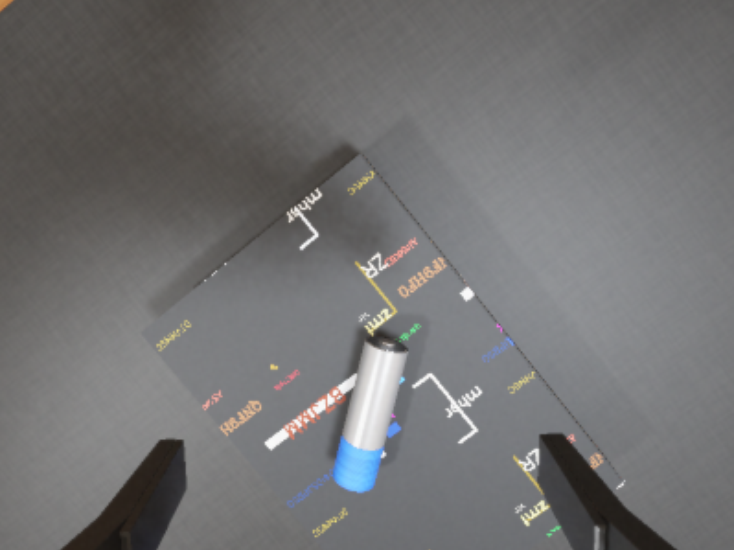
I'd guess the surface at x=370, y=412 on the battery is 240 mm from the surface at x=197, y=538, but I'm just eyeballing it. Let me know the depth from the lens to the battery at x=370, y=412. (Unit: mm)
258

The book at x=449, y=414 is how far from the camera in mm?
279

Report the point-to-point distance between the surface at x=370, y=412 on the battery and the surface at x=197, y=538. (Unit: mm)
155

